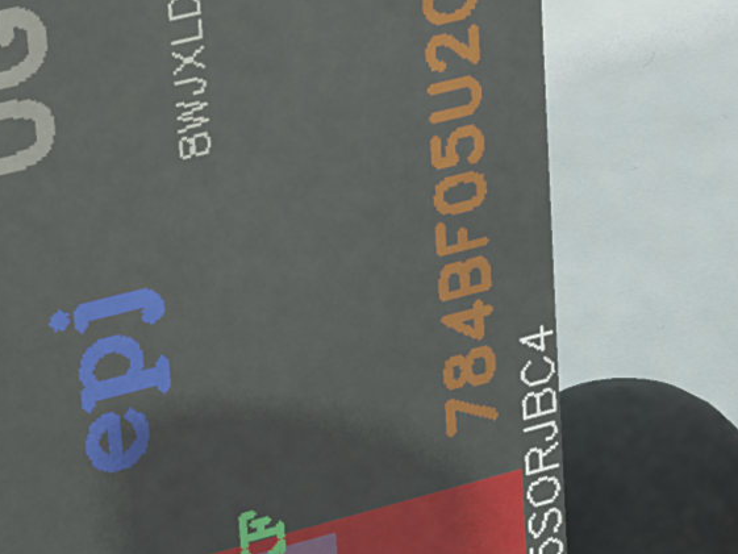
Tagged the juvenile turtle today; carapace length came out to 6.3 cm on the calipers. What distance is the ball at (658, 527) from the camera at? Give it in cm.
Estimated at 62.1 cm.

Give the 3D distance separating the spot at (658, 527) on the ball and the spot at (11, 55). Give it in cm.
Around 15.4 cm, point to point.

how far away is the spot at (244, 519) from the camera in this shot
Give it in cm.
53.7 cm or so.

